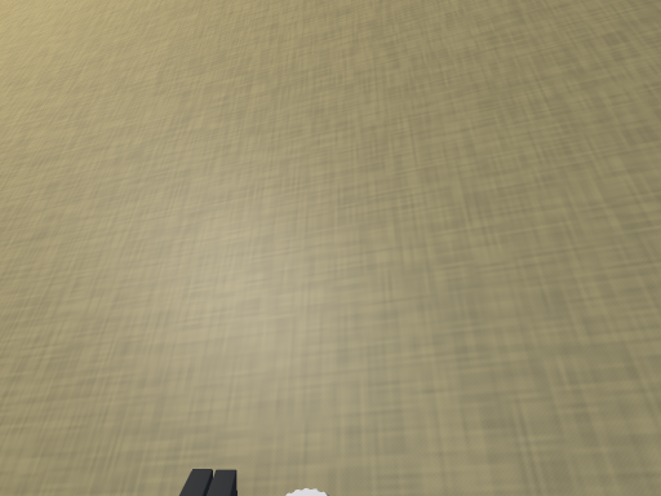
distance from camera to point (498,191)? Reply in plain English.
Depth: 175 millimeters.
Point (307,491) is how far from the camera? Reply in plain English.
Its depth is about 117 millimeters.
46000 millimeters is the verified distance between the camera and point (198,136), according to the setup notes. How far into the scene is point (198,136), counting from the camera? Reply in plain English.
Roughly 257 millimeters. The 46000 millimeters figure must have the wrong number or unit.
